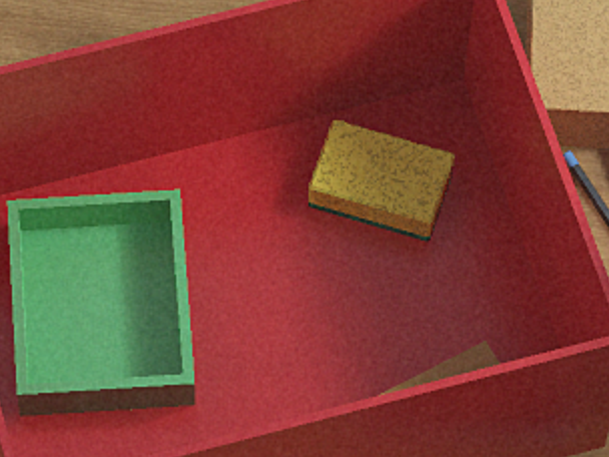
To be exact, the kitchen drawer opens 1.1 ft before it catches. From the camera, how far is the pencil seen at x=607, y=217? approximately 8.1 ft
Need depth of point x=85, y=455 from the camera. approximately 7.8 ft
